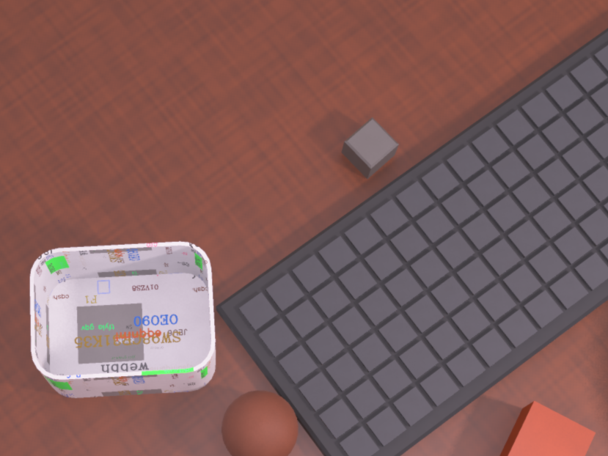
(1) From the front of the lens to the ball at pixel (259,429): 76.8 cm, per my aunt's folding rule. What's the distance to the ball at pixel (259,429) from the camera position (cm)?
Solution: The camera is 76.8 cm from the ball at pixel (259,429).
